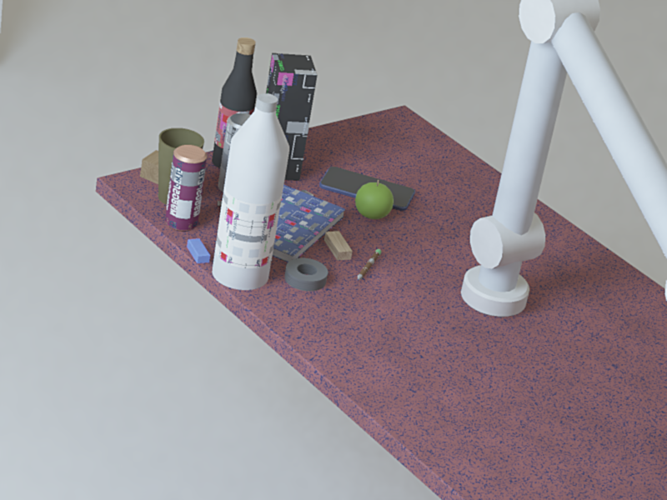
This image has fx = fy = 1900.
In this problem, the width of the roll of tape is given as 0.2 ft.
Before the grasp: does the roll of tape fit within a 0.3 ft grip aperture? yes
